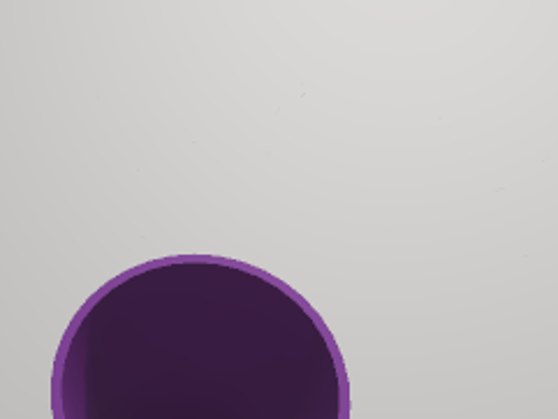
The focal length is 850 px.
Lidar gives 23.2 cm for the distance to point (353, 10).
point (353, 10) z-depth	23.2 cm.
